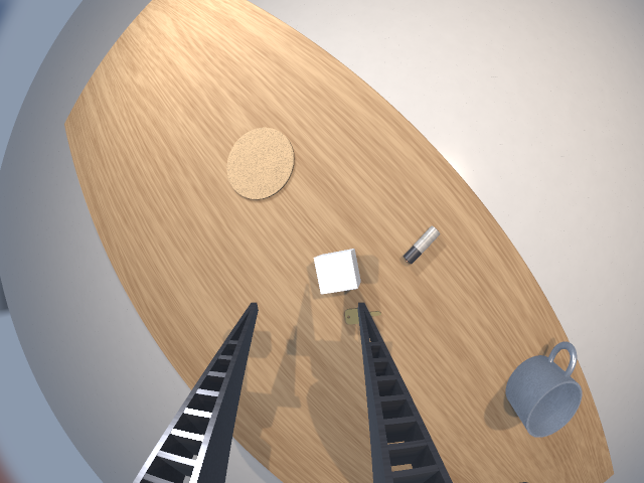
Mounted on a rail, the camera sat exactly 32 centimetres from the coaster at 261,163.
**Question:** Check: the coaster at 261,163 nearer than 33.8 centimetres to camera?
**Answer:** yes

